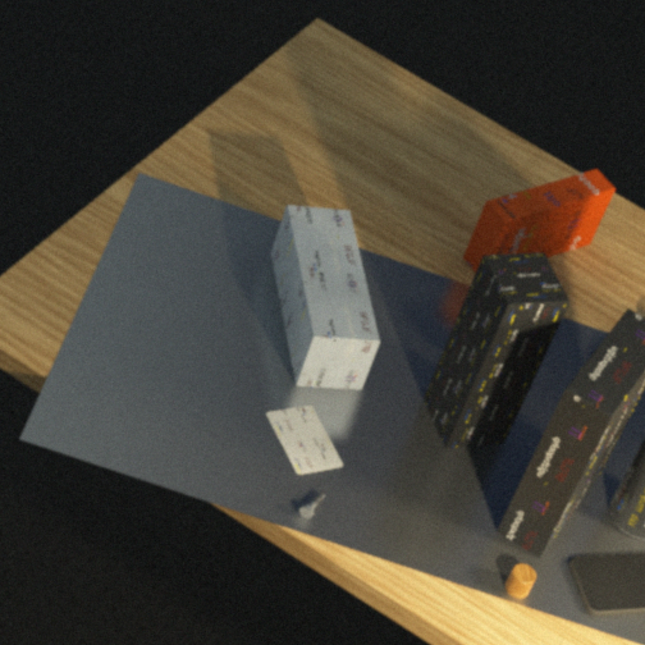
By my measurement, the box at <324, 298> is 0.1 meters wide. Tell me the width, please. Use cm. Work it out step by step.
True size = 10.0 cm (your figure)
There's nothing to calculate: the width is 10.0 cm.
